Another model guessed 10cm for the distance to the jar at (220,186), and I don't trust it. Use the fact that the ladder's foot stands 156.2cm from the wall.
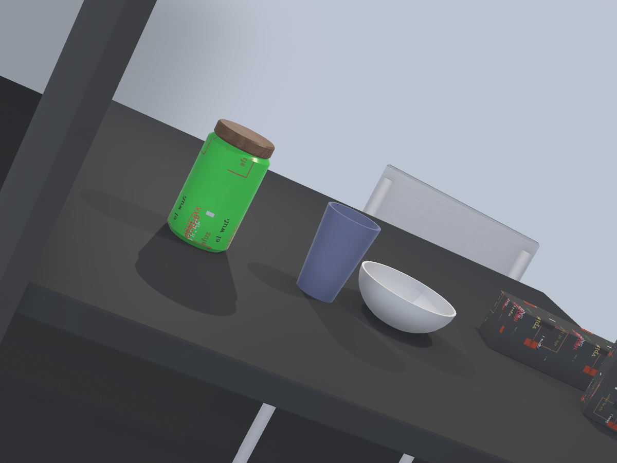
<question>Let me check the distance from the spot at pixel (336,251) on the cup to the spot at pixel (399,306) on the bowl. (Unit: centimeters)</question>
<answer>10.2 cm</answer>
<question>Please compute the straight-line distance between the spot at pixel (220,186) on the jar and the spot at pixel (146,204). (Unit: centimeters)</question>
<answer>12.8 cm</answer>
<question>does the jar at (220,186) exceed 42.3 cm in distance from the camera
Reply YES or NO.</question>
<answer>YES</answer>
